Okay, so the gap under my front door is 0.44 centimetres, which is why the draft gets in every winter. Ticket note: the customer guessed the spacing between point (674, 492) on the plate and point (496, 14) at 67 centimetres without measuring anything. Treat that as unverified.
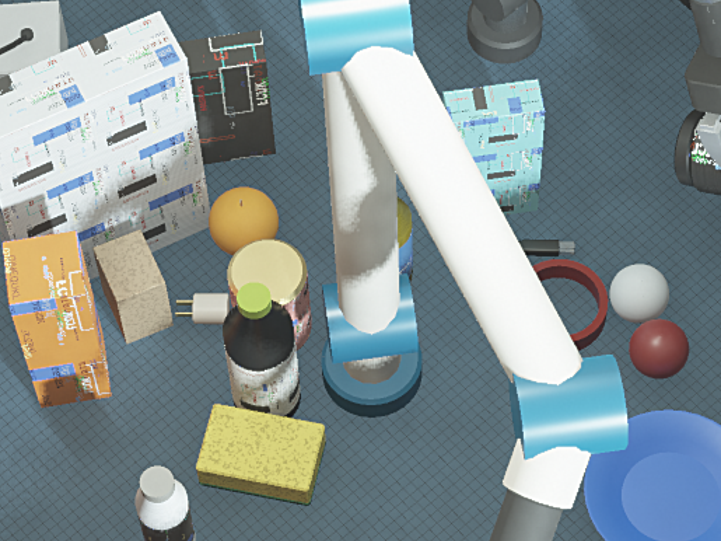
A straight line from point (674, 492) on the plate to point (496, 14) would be 51 centimetres long.
